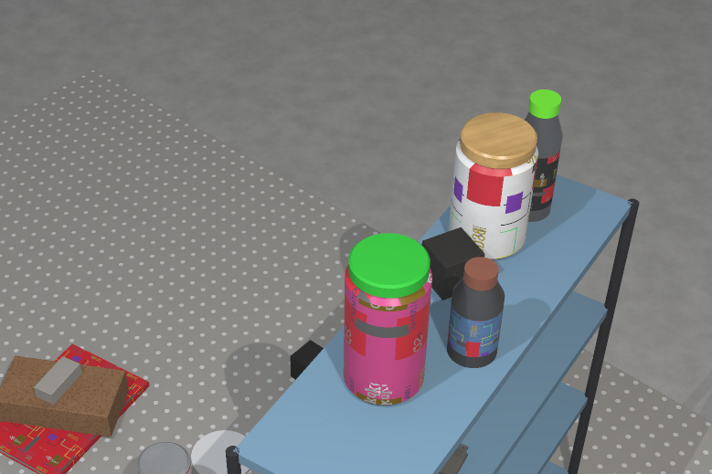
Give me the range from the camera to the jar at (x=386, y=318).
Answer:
42.2 inches
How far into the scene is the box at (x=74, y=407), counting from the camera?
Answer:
67.9 inches
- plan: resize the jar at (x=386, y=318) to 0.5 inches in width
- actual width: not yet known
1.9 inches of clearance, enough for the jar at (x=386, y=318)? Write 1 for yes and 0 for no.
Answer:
0
